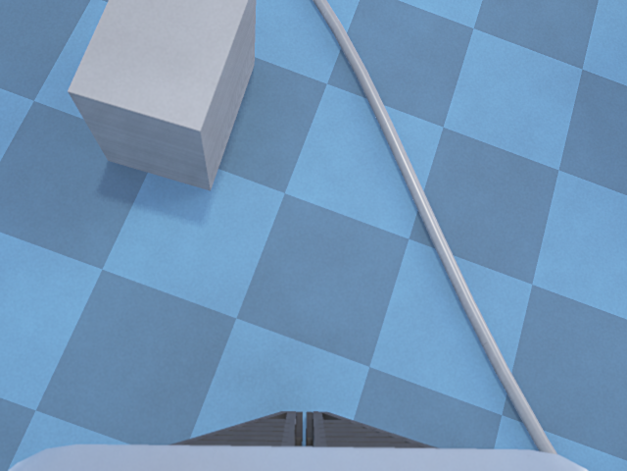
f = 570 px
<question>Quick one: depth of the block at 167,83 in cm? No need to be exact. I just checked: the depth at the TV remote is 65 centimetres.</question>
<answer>Roughly 14 centimetres.</answer>
